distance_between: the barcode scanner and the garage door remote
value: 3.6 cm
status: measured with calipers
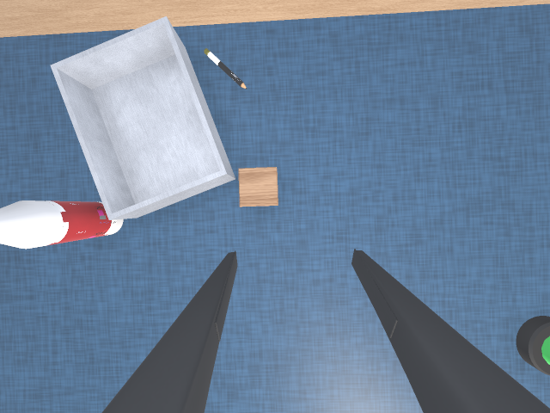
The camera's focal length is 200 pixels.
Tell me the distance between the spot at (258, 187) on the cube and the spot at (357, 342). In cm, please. Approximately 32.1 cm
